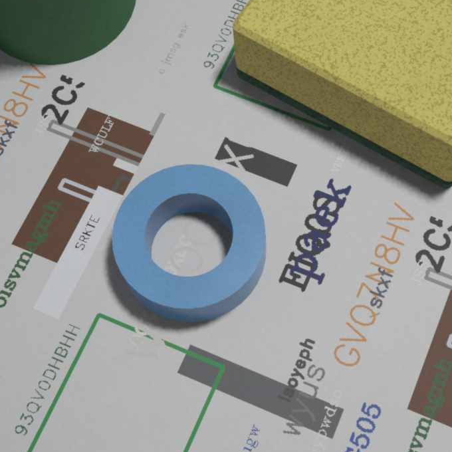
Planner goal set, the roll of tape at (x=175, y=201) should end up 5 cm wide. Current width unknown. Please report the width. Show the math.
Depth ≈ 32.8 cm
Opposite edges: (123, 276), (259, 208)
Size in pixels = √((259 − 123)² + (276 − 208)²) = 152 px
Focal length ≈ 910 px
Physical size = depth × size in pixels ÷ focal length = 32.8 × 152 ÷ 910 = 5.5 cm
